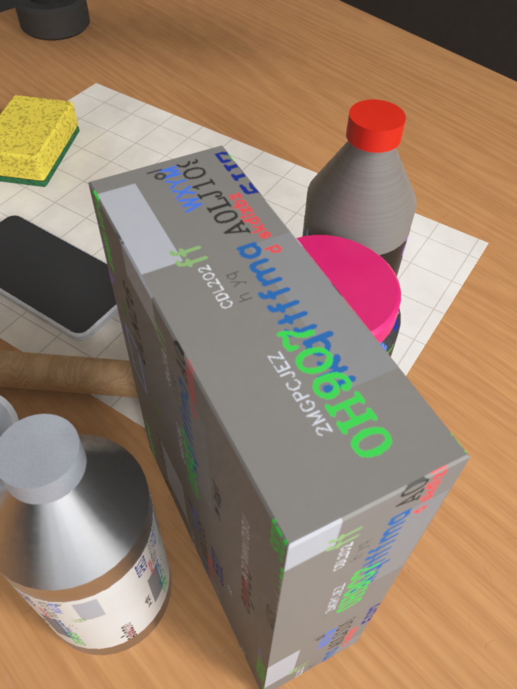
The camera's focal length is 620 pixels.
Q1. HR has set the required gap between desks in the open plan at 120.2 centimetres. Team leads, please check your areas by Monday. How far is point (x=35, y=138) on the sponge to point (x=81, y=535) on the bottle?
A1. 42.9 centimetres

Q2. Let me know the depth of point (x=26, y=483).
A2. It's 21.4 centimetres away.

